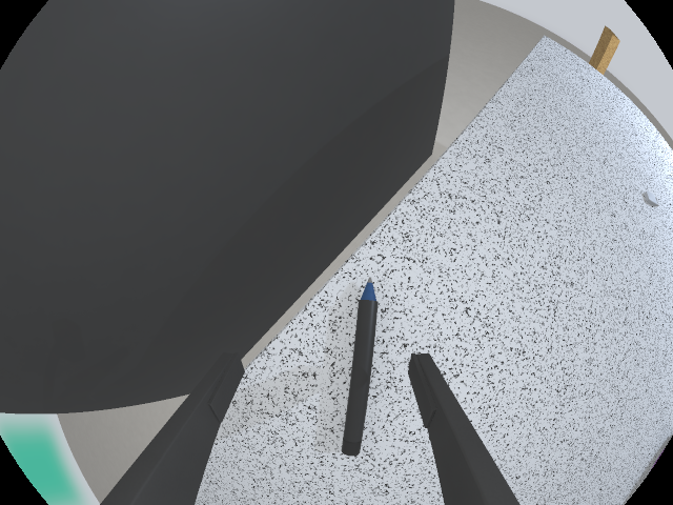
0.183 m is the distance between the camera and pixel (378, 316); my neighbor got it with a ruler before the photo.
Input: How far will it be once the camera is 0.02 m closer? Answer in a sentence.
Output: Going by the figure you gave, it's 0.163 m.
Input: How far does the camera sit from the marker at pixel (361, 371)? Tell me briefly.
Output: 0.158 m from the camera.
